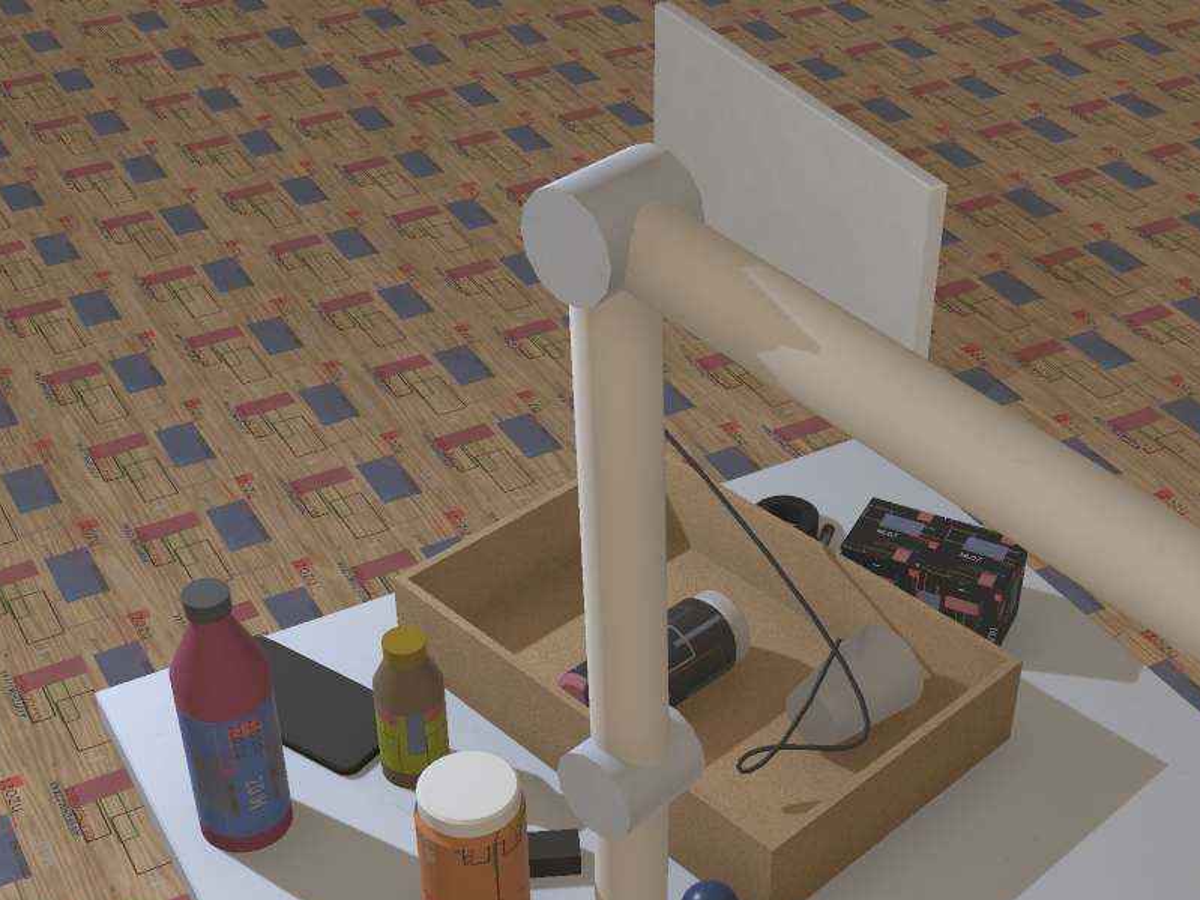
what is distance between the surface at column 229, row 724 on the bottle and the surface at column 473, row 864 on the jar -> Roughly 199 millimetres.
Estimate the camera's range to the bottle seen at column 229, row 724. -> Roughly 1179 millimetres.
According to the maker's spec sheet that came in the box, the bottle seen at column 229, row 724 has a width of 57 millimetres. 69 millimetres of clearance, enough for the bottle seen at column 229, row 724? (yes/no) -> Yes.
